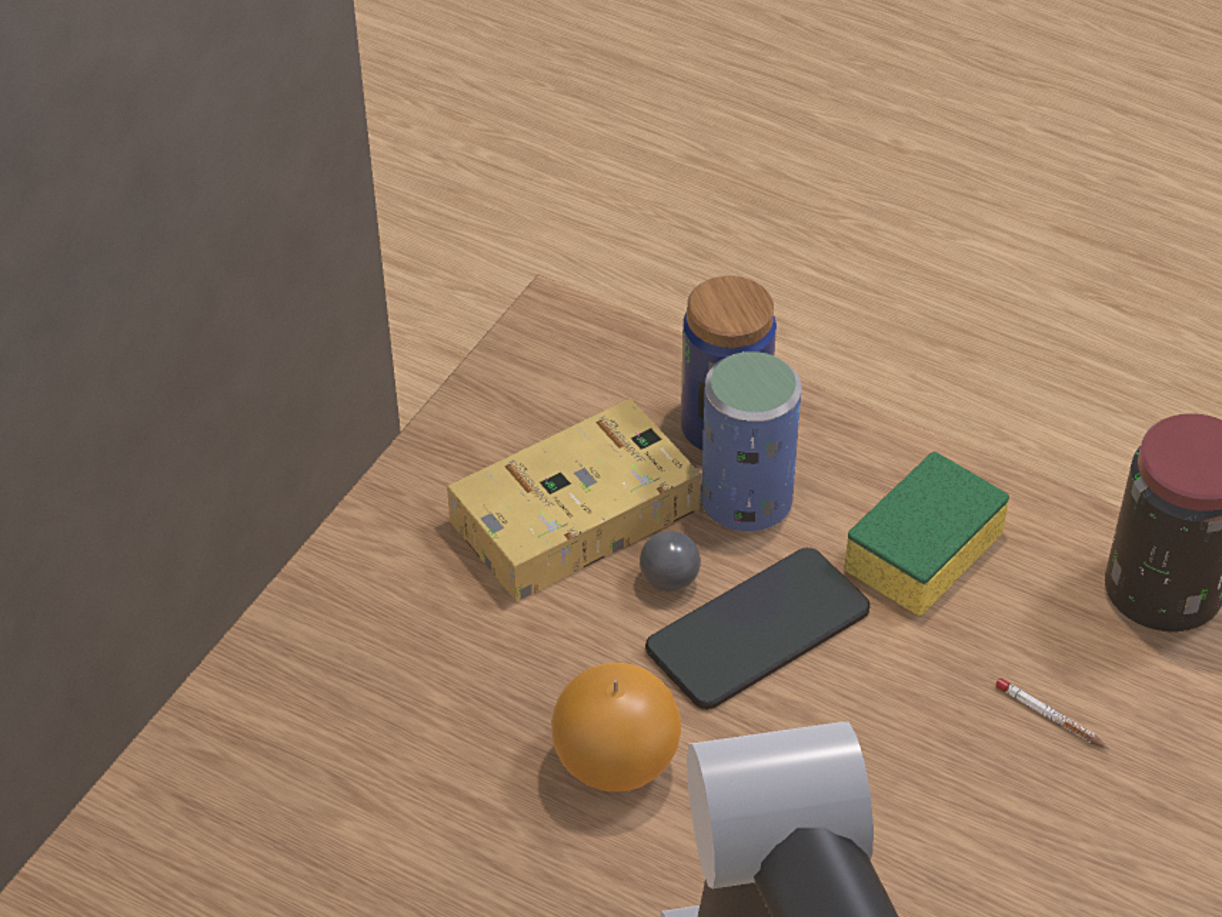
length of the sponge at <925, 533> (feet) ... 0.4
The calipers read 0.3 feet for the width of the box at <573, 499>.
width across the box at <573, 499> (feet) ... 0.3
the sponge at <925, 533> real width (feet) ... 0.2
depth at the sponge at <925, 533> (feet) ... 5.2
